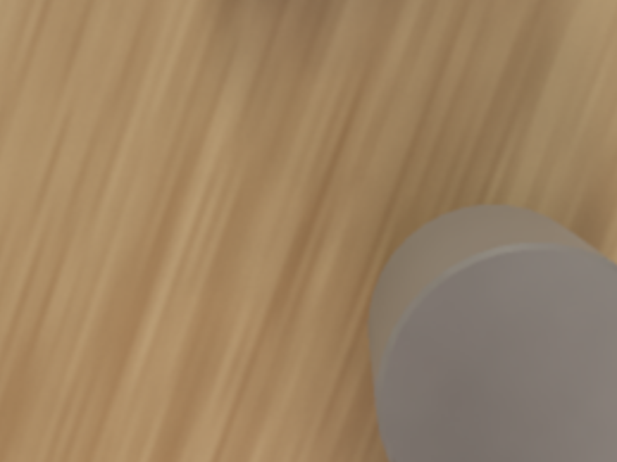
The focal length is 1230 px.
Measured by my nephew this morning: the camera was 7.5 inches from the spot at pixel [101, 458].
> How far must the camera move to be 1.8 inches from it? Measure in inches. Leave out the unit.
5.7
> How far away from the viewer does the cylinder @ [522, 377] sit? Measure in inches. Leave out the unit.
5.7
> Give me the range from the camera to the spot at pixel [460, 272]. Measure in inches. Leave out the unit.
5.6
